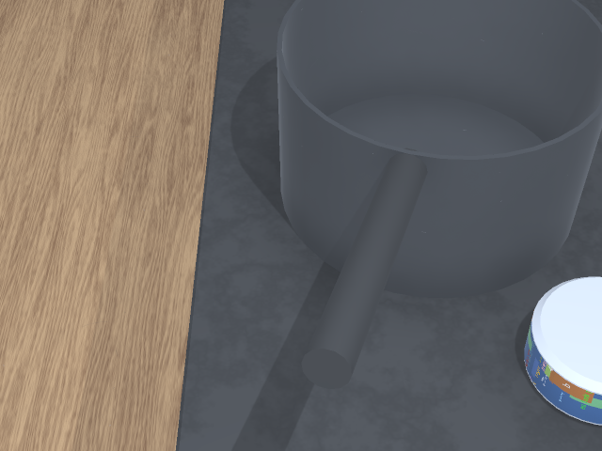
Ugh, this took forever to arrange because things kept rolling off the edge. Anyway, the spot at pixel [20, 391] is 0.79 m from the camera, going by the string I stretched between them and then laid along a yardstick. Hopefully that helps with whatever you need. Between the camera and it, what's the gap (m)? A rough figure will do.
0.79 m
